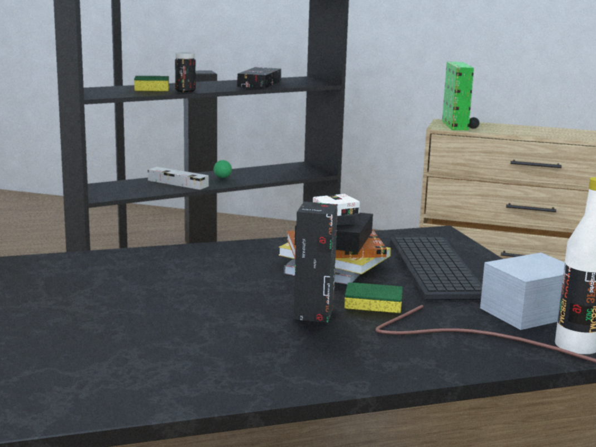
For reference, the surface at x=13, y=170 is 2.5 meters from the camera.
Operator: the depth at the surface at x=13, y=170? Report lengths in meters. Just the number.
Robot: 2.5
